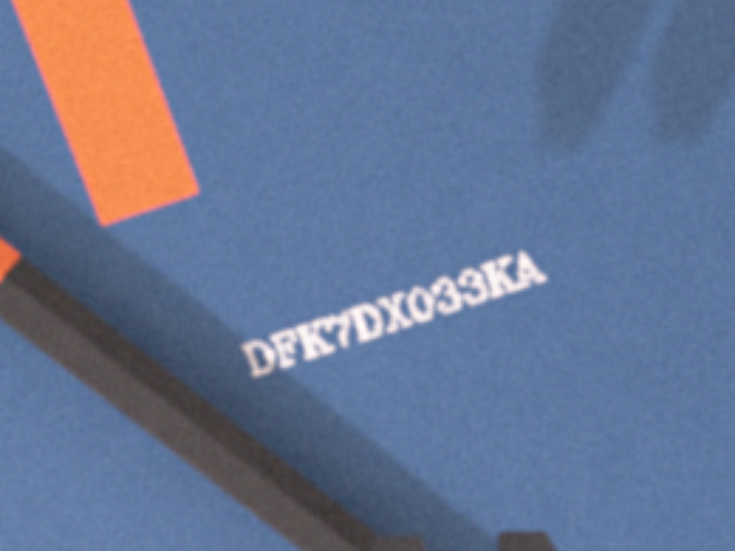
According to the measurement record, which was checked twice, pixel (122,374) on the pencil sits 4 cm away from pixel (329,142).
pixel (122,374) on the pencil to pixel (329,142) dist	4 cm
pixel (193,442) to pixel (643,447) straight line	6 cm
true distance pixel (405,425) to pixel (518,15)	6 cm
